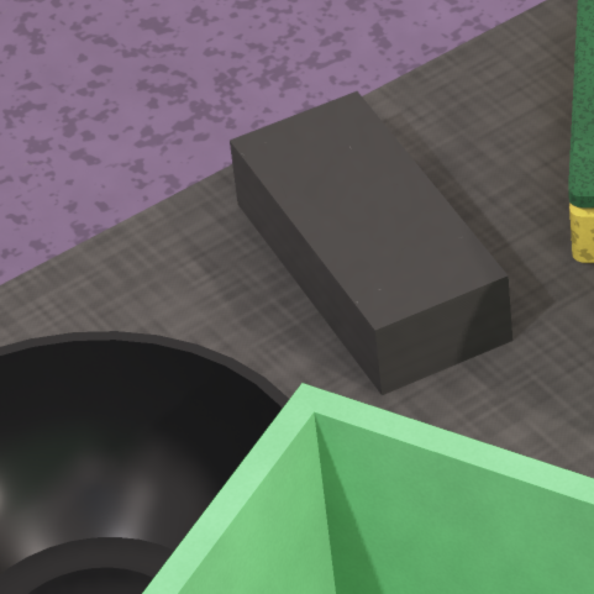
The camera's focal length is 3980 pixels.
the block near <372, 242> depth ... 101 centimeters
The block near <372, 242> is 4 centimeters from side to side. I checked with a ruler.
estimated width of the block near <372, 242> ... 4 centimeters
